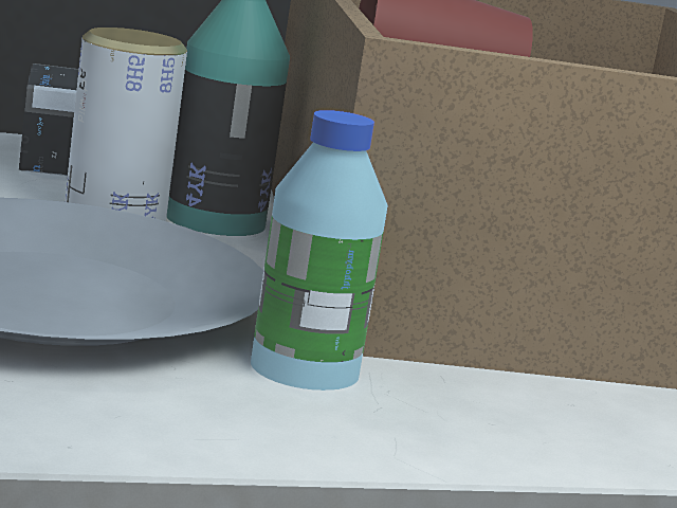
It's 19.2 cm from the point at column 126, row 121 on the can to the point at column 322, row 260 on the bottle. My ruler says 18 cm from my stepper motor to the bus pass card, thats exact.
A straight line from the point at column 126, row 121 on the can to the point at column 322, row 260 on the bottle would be 19.2 cm long.
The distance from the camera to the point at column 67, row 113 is 82.1 cm.
